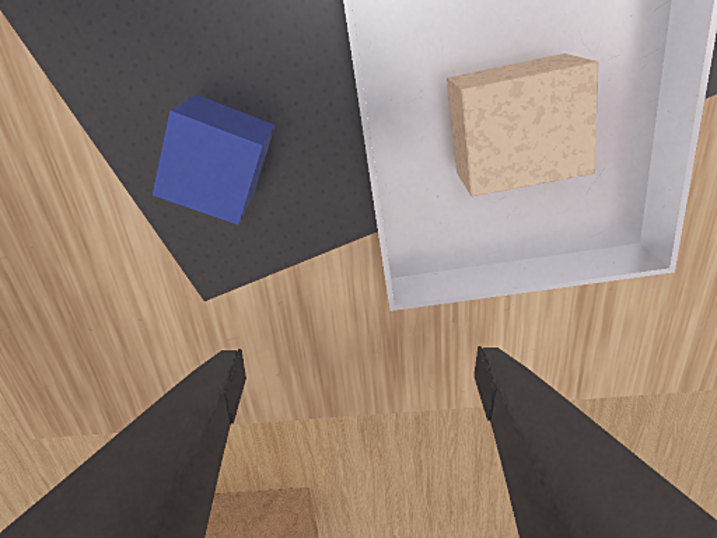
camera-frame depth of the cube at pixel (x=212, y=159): 24.1 cm.
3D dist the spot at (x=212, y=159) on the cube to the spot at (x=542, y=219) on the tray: 19.7 cm.
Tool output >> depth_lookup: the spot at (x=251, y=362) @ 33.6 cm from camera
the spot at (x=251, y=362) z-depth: 33.6 cm.
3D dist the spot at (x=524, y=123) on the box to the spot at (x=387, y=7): 8.4 cm.
